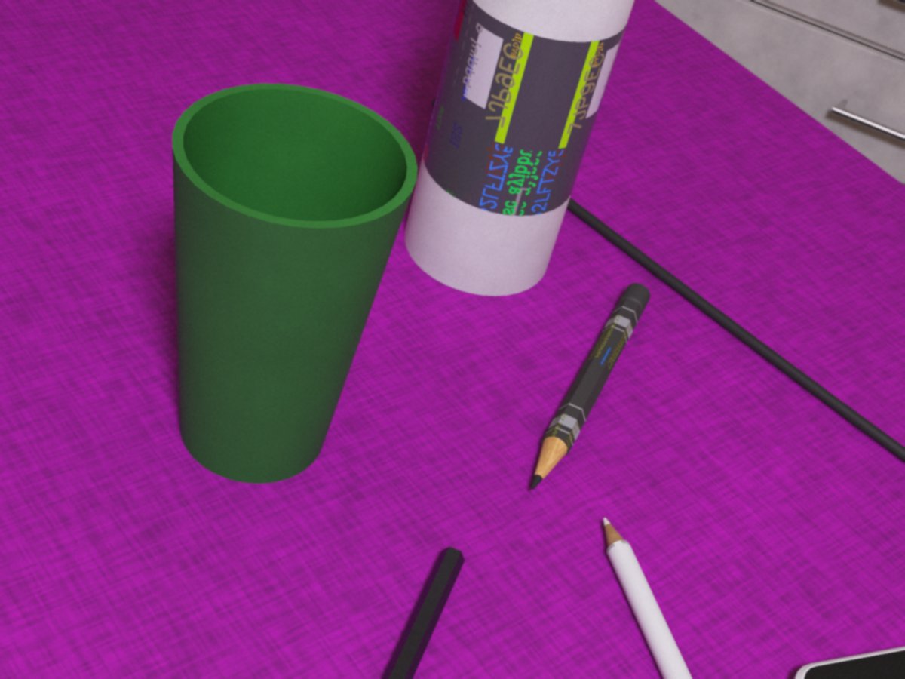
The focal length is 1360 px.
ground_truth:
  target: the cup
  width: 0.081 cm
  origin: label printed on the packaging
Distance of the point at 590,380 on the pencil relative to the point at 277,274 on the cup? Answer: around 16.3 cm
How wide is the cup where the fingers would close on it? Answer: About 6 cm, going by the photo. Is 0.081 cm a typo?
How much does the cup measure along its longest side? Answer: around 12.5 cm
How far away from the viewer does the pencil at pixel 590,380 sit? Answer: around 49.7 cm
